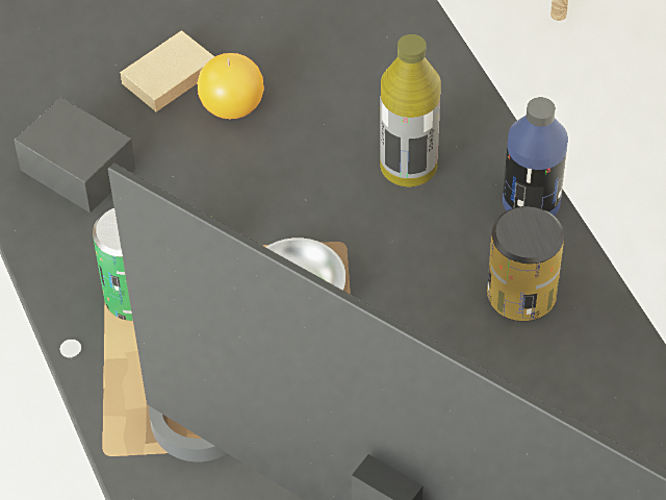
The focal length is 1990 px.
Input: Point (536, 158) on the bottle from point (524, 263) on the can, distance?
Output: 0.4 ft
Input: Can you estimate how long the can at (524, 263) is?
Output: 0.4 ft
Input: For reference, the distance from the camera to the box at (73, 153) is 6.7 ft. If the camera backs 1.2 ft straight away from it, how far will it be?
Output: 7.9 ft
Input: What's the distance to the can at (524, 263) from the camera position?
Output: 6.2 ft
